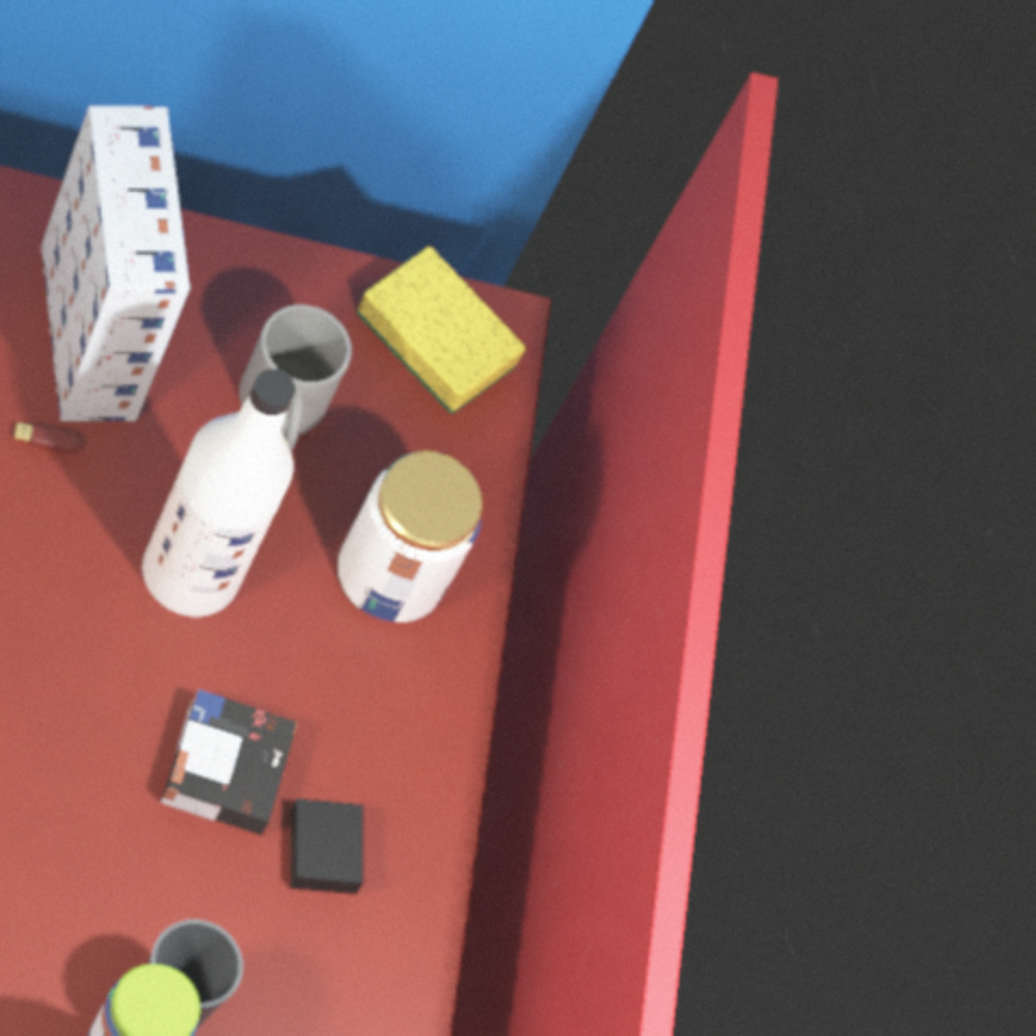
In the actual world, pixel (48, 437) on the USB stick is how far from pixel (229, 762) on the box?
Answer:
0.3 m.
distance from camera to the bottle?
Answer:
3.35 m.
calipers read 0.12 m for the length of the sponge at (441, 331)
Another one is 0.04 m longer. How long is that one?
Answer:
0.16 m.
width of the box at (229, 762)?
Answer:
0.08 m.
